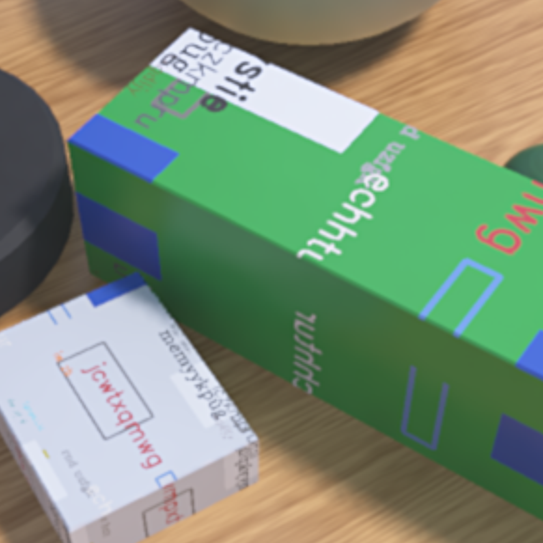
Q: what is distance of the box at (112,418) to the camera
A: about 41 cm
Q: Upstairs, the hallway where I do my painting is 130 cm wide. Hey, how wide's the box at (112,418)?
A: about 7 cm
